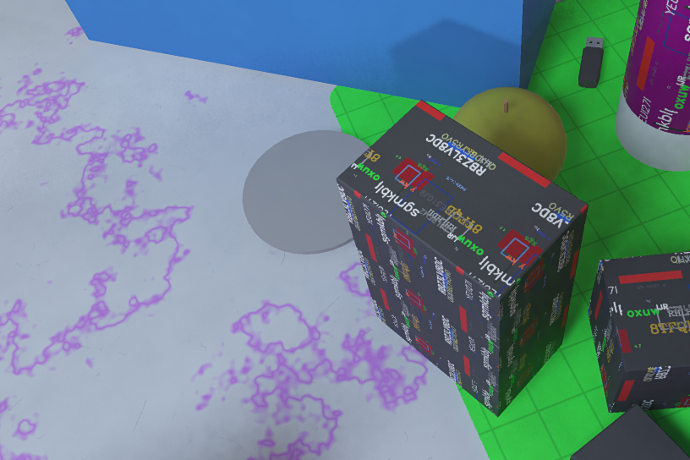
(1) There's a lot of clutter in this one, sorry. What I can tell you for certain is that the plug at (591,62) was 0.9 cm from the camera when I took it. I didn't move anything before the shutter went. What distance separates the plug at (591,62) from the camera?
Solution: I think there's been a mix-up: it looks like 58 cm, not 0.9 cm.
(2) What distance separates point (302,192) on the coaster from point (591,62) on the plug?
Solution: approx 23.3 cm
